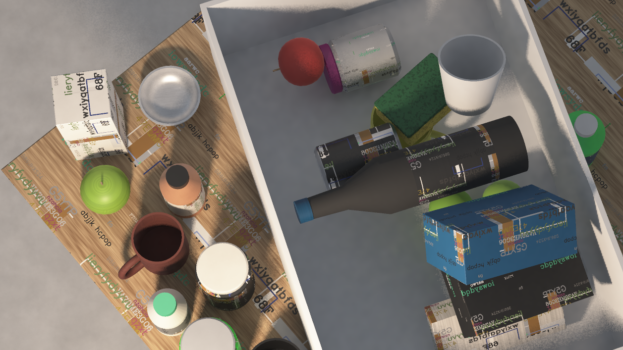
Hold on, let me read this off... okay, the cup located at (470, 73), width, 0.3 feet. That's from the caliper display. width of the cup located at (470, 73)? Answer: 0.3 feet
